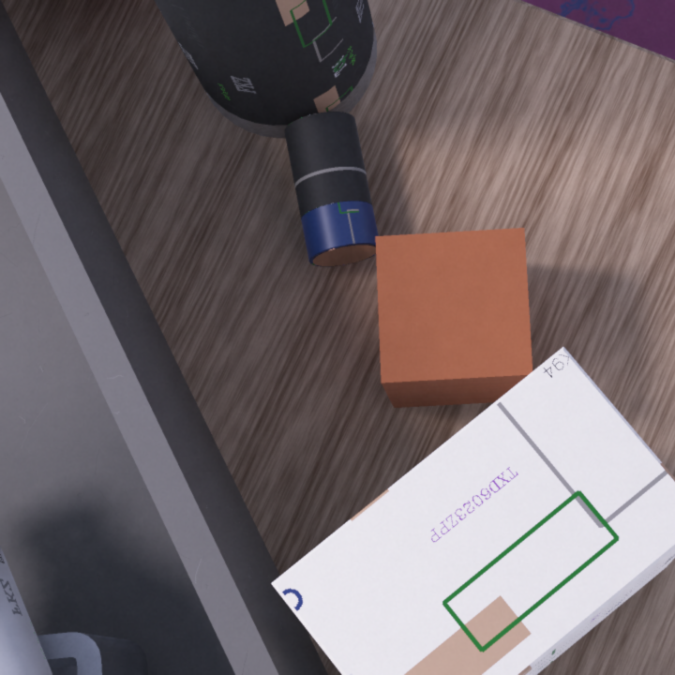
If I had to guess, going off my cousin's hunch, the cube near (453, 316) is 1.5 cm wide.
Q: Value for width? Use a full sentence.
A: The physical width of the cube near (453, 316) comes out to 4.9 cm.
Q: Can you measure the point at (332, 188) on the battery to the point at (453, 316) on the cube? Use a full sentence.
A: As the crow flies, the point at (332, 188) on the battery to the point at (453, 316) on the cube is 7.2 cm.
